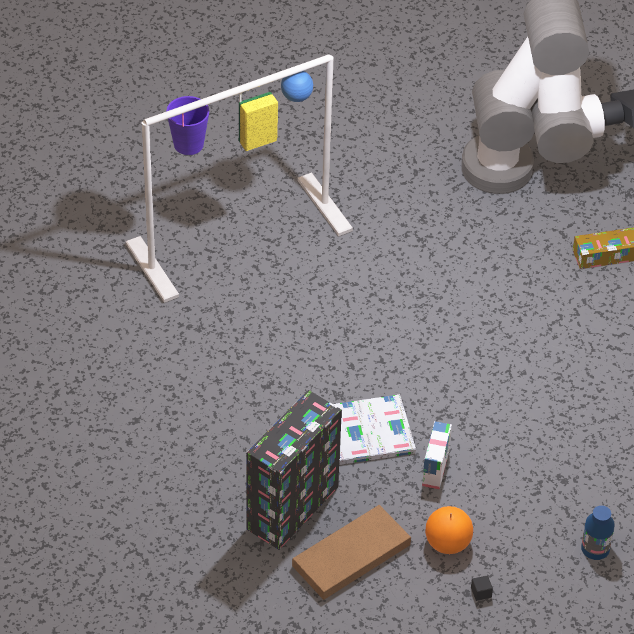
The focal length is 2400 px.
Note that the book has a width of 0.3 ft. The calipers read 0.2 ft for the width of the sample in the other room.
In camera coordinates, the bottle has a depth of 10 ft.
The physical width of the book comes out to 0.3 ft.
